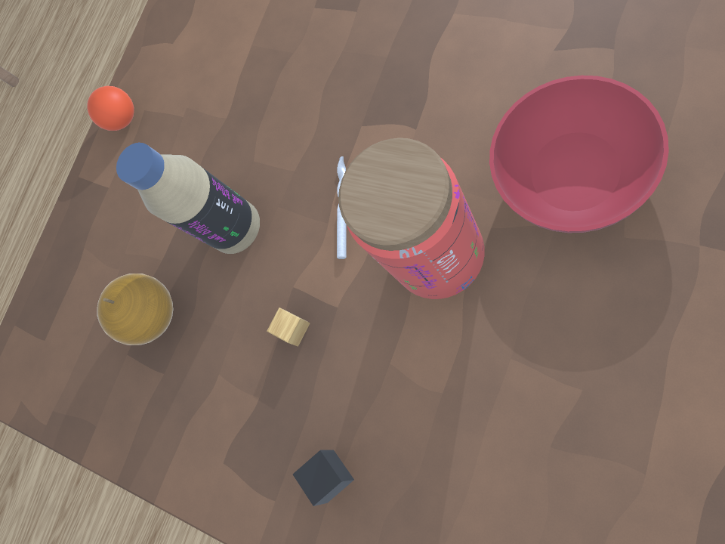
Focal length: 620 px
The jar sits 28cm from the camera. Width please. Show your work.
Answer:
Depth ≈ 28.0 cm (your figure)
Opposite edges: (374, 259), (456, 177)
Size in pixels = √((456 − 374)² + (259 − 177)²) = 116 px
Real size = depth × size in pixels ÷ focal length = 28.0 × 116 ÷ 620 = 5.2 cm
